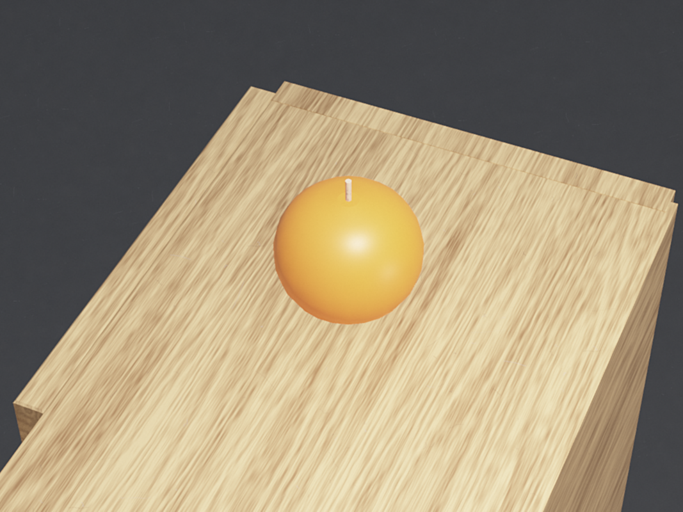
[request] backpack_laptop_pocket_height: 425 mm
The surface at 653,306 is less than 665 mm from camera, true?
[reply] no
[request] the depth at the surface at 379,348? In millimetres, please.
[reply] 717 mm
